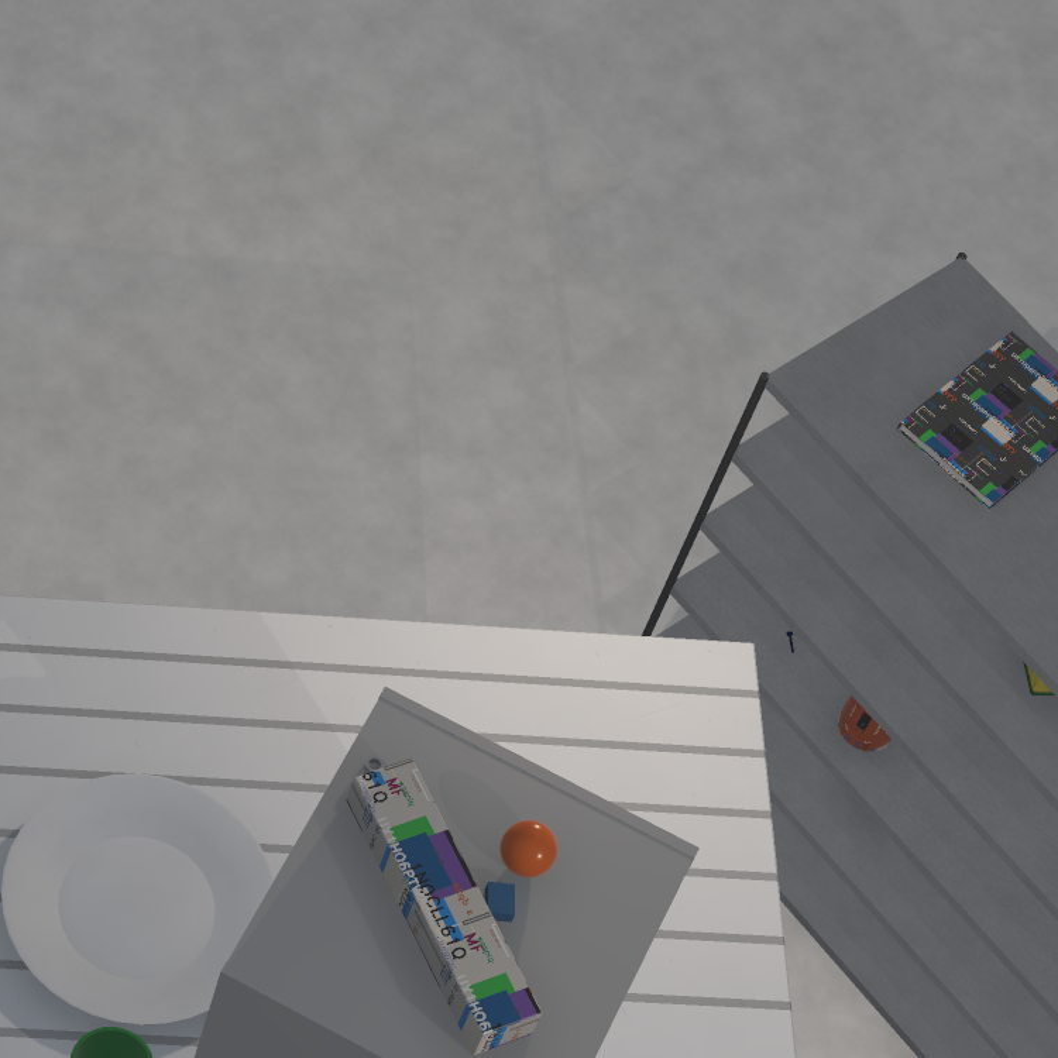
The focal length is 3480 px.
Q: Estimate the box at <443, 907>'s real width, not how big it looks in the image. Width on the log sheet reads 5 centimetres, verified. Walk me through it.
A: Physical size ~ 5.0 cm (your figure)
Answer: 5.0 cm
